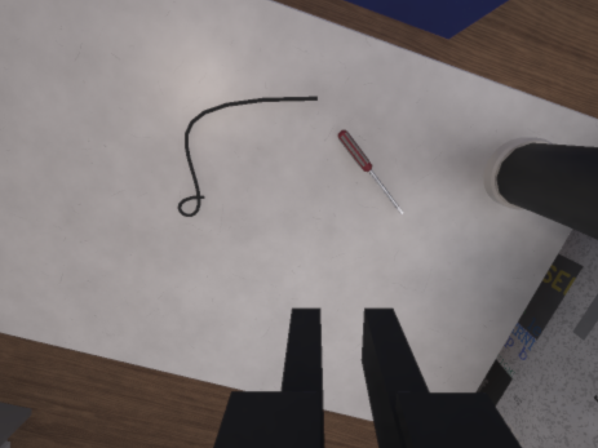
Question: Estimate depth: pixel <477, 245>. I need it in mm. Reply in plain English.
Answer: The camera sees pixel <477, 245> at a depth of 419 millimetres.

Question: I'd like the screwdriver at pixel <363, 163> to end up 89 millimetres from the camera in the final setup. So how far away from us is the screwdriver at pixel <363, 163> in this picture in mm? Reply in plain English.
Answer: Along the camera's viewing axis, the screwdriver at pixel <363, 163> is 378 millimetres out.

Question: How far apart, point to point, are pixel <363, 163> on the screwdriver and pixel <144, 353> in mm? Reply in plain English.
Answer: The direct distance between pixel <363, 163> on the screwdriver and pixel <144, 353> works out to 441 millimetres.

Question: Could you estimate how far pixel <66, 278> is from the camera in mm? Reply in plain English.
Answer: Relative to the camera, pixel <66, 278> sits at a depth of 455 millimetres.

